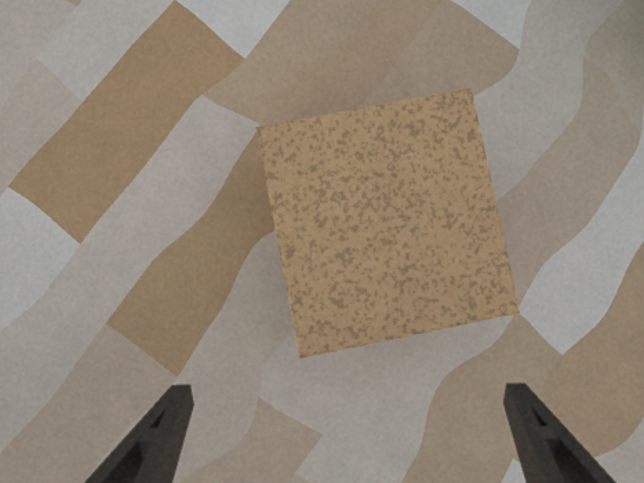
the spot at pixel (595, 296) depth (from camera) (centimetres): 19.9
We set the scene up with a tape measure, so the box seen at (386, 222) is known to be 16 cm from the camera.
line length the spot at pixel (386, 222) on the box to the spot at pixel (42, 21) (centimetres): 14.5
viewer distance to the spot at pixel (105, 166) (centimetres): 20.2
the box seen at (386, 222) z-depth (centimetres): 16
